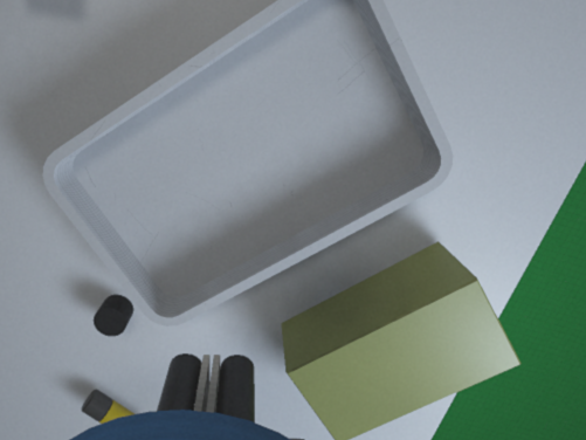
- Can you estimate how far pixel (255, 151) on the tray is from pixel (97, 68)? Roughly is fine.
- About 0.09 metres apart.
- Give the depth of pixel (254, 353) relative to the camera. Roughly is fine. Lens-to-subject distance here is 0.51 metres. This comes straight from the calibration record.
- Based on your figure, 0.51 metres.
